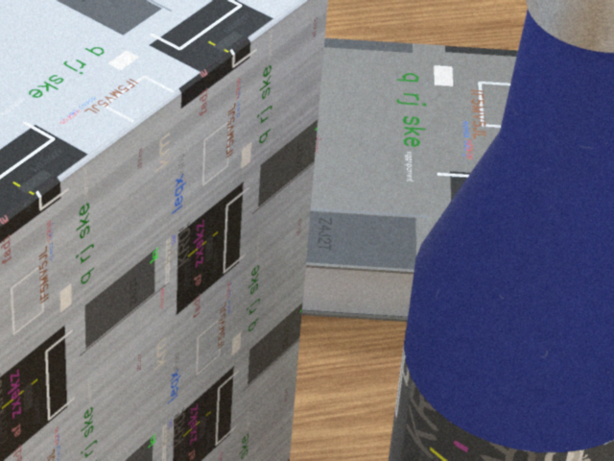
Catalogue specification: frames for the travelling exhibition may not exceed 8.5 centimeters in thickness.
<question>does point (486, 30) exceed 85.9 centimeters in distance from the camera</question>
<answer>No</answer>
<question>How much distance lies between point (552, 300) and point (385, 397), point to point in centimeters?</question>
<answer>About 19.5 centimeters</answer>
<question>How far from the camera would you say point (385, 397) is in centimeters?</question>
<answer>About 60.2 centimeters</answer>
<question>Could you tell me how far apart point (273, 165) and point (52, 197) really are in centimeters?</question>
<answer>About 8.3 centimeters</answer>
